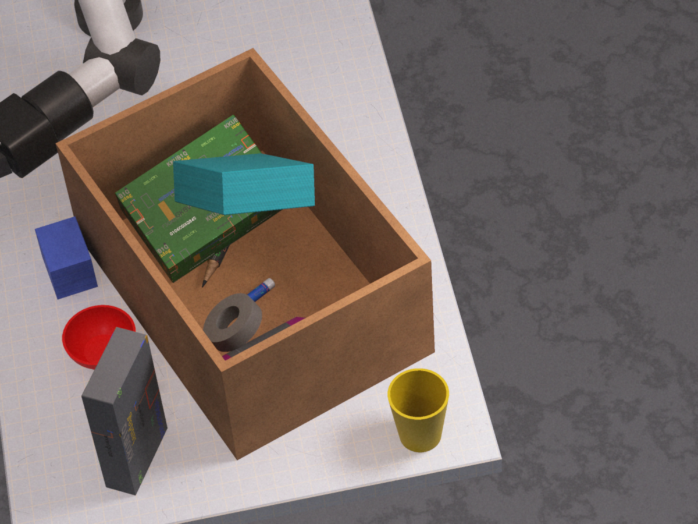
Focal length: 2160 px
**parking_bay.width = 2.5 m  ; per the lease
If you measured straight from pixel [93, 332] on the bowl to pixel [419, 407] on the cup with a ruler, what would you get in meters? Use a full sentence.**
Pixel [93, 332] on the bowl and pixel [419, 407] on the cup are 0.39 m apart.

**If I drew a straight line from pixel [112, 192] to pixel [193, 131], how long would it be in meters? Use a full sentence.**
The segment joining pixel [112, 192] and pixel [193, 131] has a length of 0.12 m.

